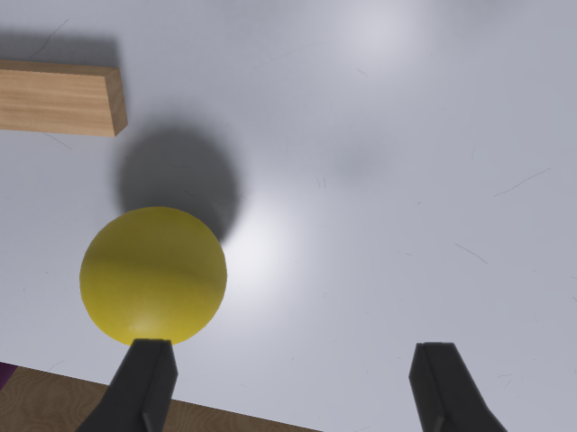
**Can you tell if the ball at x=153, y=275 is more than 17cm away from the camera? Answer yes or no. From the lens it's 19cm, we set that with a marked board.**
Yes

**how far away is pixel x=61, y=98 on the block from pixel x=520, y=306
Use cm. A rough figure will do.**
29cm

